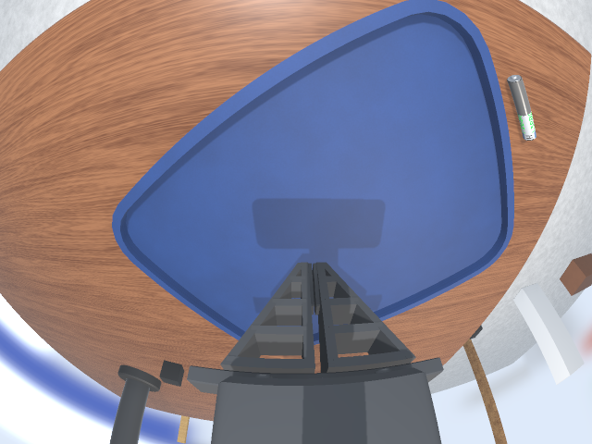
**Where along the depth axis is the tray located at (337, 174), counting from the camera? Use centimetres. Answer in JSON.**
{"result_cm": 13.1}

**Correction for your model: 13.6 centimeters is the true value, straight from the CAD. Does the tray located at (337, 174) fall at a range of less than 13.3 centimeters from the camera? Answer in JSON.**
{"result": false}

